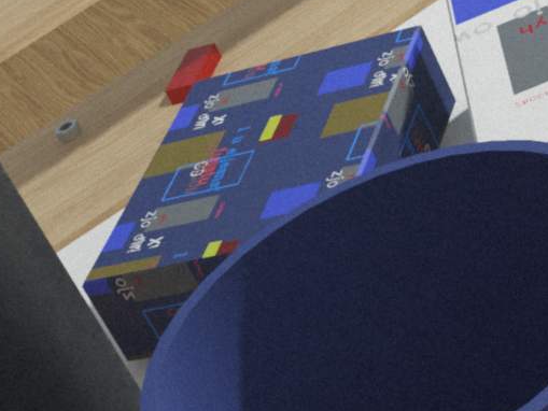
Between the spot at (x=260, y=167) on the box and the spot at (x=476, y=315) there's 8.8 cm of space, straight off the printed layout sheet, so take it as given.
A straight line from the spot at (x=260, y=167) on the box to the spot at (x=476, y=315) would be 8.8 cm long.
